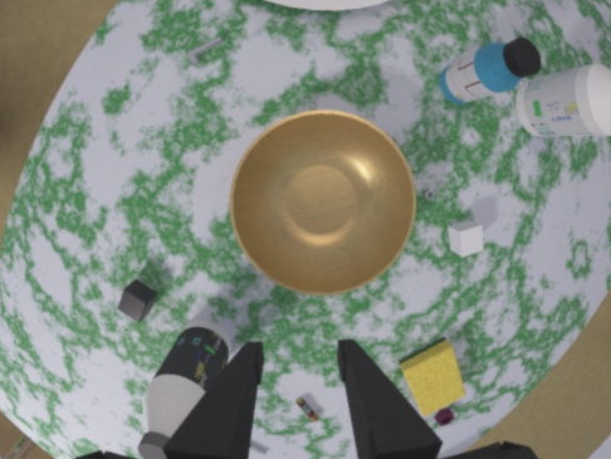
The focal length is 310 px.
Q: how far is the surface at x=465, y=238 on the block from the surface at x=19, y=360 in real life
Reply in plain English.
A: Looks like 70 centimeters.
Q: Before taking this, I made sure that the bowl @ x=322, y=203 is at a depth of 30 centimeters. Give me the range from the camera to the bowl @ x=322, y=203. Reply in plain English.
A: 30 centimeters from the camera.
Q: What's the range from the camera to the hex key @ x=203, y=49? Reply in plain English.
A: Depth: 26 centimeters.
